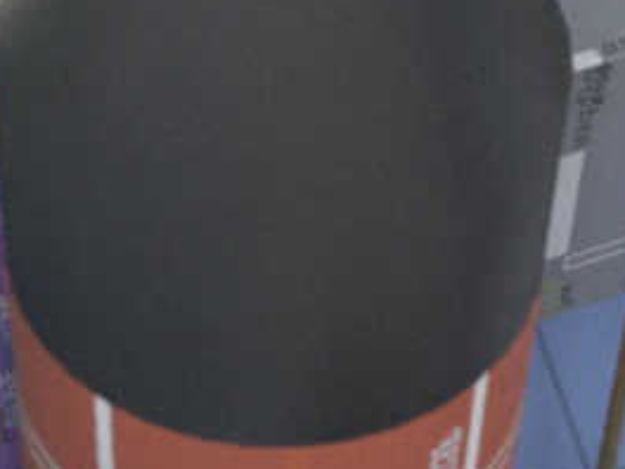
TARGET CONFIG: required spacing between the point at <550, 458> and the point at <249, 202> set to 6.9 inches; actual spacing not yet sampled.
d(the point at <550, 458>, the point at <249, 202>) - 9.1 inches.
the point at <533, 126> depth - 12.2 inches.
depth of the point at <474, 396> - 13.2 inches.
